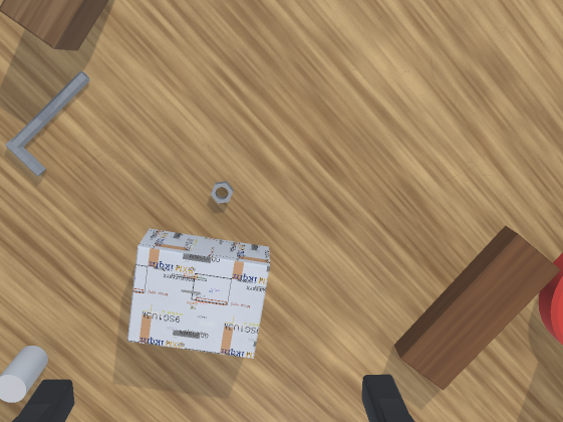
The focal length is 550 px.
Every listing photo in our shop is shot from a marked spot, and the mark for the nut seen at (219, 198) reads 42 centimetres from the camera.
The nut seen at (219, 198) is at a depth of 42 centimetres.
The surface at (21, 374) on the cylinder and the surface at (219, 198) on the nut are 20 centimetres apart.
